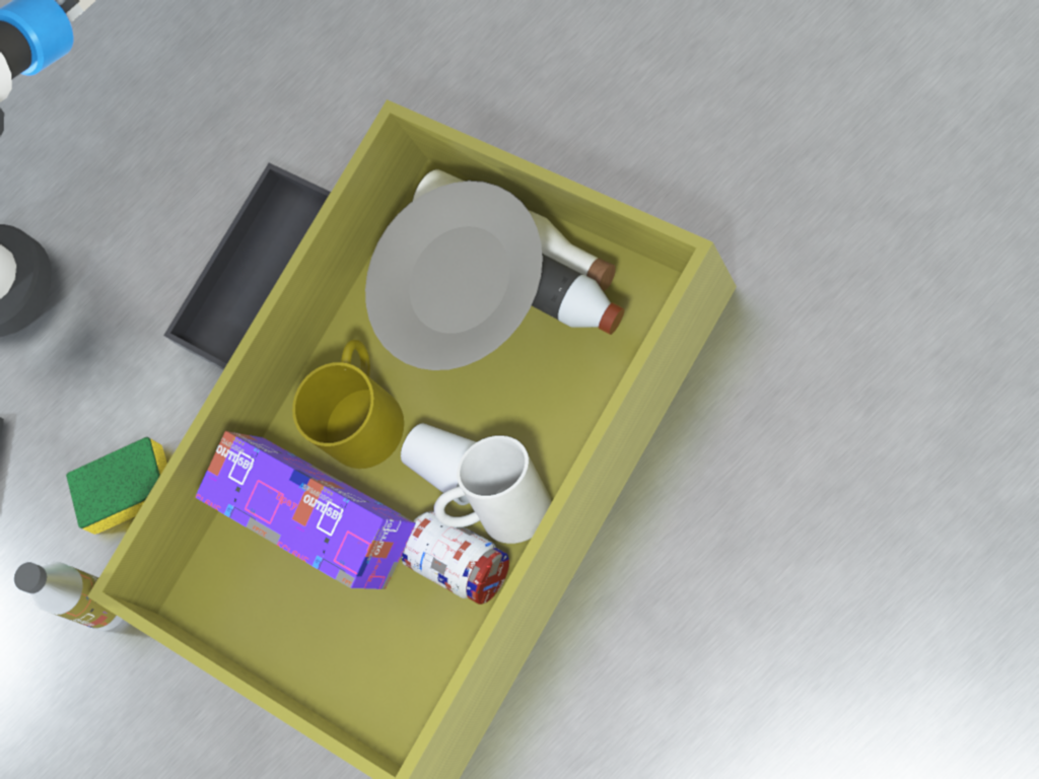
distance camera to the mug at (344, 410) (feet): 6.3
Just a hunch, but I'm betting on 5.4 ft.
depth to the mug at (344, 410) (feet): 6.3
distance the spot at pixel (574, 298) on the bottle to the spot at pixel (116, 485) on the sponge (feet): 1.8
